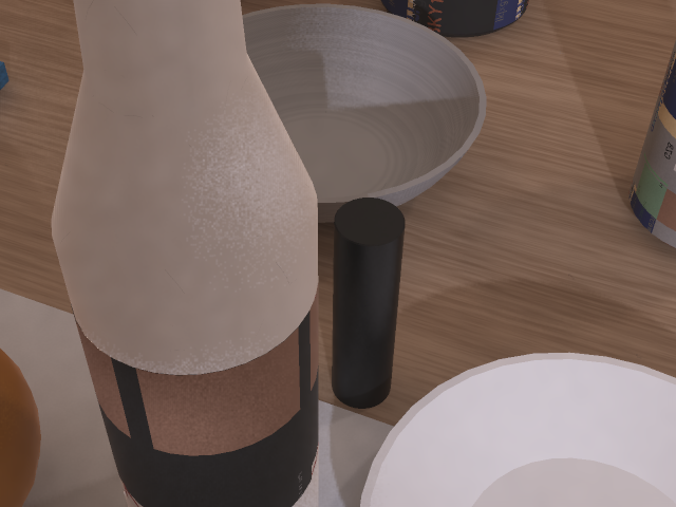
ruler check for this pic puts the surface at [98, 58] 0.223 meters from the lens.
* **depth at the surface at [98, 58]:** 0.223 meters
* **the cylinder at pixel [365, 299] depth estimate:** 0.389 meters
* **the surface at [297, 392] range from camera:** 0.306 meters
